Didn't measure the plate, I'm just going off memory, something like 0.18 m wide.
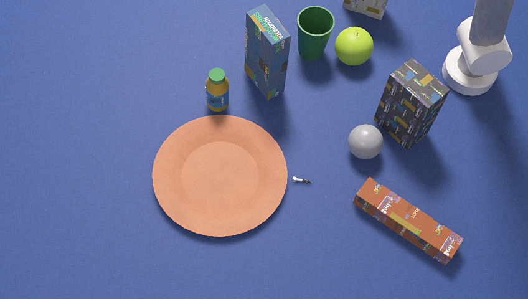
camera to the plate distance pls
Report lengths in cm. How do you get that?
Actual size ≈ 24.9 cm
Edge pixels: (153, 171), (286, 180)
Size in pixels = √((286 − 153)² + (180 − 171)²) = 133 px
Focal length ≈ 680 px
Distance = focal length × actual size / size in pixels = 680 × 24.9 / 133 = 127.3 cm
